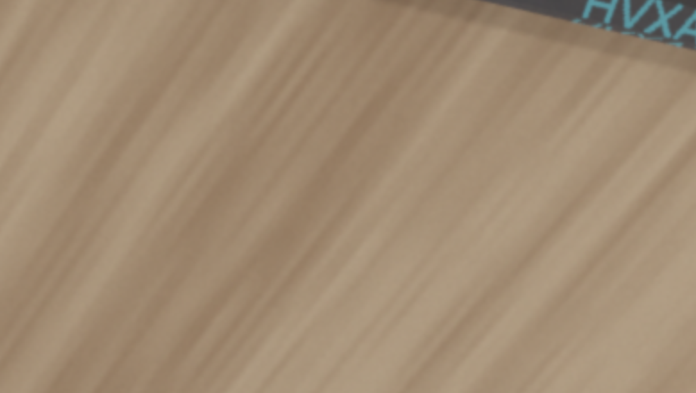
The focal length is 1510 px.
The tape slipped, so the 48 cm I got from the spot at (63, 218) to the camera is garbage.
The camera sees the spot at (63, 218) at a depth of 20.6 cm.
